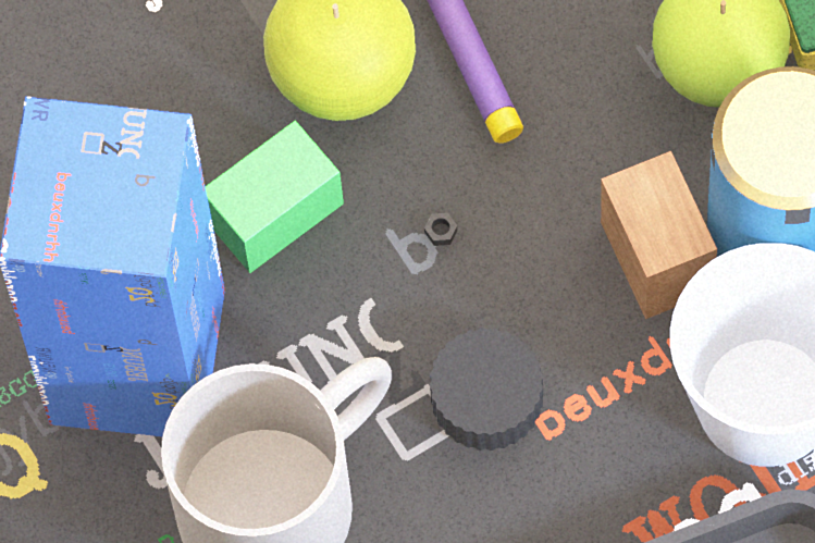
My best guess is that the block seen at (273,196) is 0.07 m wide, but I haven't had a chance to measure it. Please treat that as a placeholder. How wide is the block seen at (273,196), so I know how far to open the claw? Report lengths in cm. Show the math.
Distance from the camera ≈ 221.0 cm
Opposite edges: (219, 235), (326, 156)
Size in the image = √((326 - 219)² + (235 - 156)²) = 133 px
Focal length ≈ 4980 px
True size = distance from the camera × size in the image / focal length = 221.0 × 133 / 4980 = 5.9 cm
